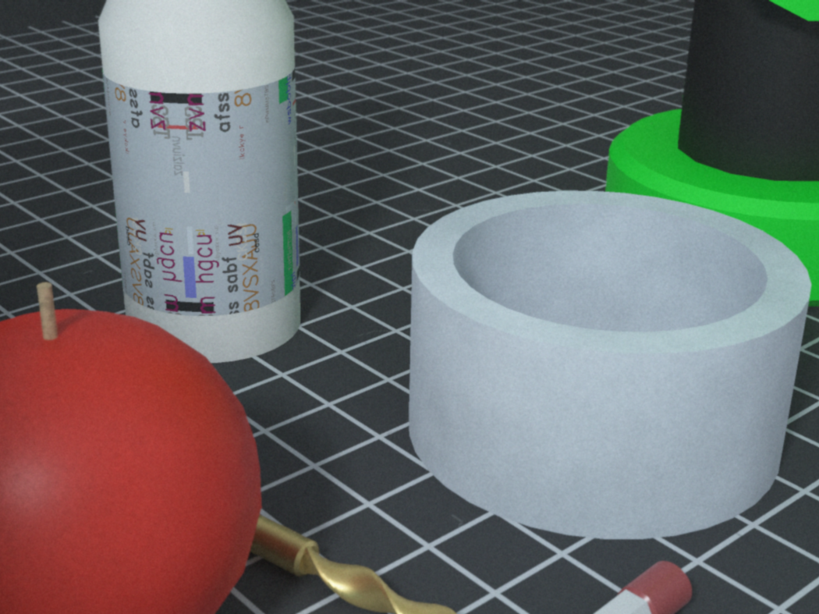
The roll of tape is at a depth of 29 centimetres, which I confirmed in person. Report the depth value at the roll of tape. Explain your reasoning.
Distance from the camera = 29.0 cm, as given
So the depth is 29.0 cm.
